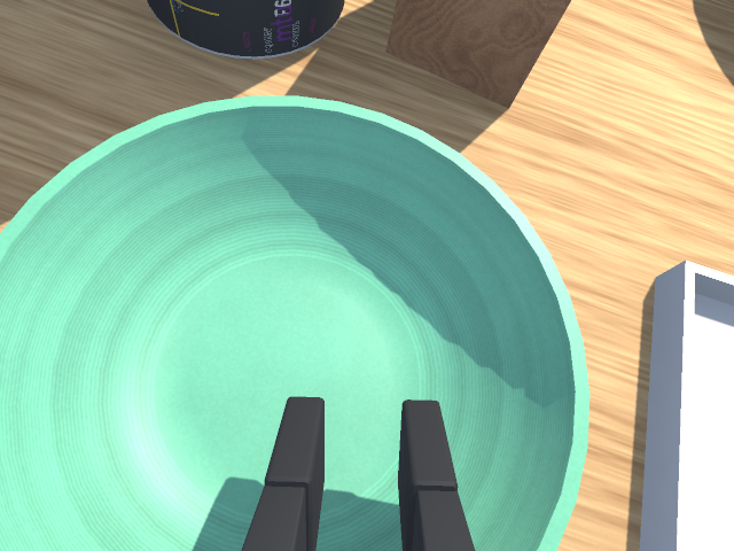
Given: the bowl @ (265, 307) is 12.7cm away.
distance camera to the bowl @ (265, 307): 12.7cm.
